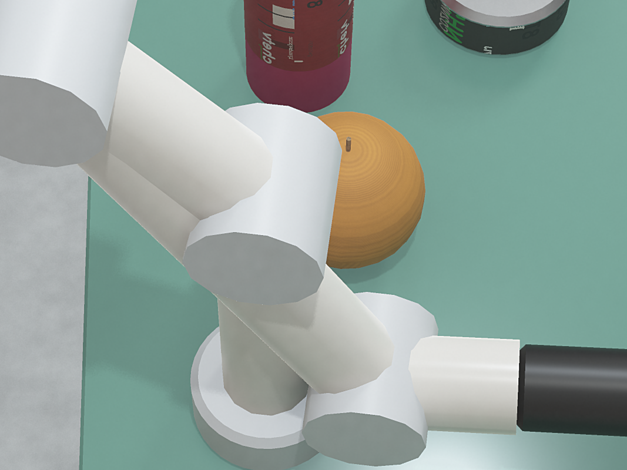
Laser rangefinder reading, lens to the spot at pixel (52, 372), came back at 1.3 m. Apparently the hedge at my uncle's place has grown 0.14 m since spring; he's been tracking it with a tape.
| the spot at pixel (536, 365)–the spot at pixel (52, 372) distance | 0.716 m |
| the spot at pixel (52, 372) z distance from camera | 1.3 m |
